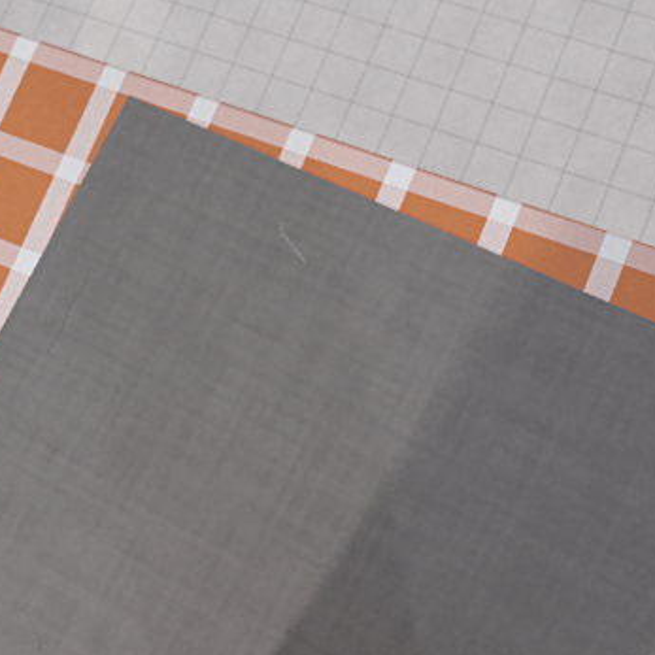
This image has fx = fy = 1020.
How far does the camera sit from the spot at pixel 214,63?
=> 1270mm
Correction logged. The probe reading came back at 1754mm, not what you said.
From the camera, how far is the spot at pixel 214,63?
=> 1754mm
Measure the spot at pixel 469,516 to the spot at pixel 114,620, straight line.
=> 148mm
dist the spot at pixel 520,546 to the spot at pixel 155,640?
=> 148mm
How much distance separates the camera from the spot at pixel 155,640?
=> 400mm
